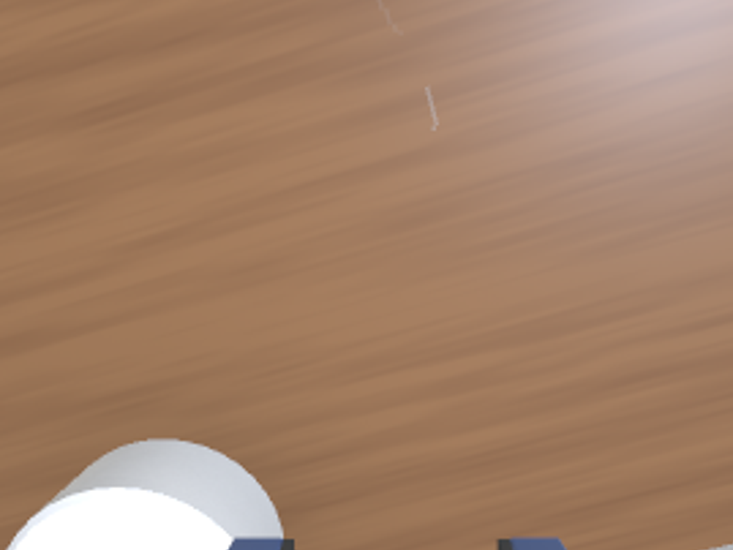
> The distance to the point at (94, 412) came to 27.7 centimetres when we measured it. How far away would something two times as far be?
55.4 centimetres
